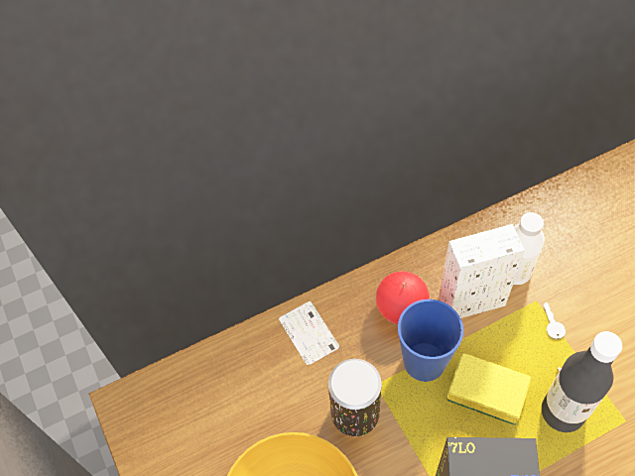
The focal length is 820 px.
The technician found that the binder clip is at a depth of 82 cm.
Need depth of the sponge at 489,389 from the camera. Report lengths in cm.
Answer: 109.8 cm.
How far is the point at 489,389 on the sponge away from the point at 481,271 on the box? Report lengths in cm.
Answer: 16.3 cm.
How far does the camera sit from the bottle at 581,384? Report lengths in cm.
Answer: 96.7 cm.
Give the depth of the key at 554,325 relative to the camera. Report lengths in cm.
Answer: 116.9 cm.
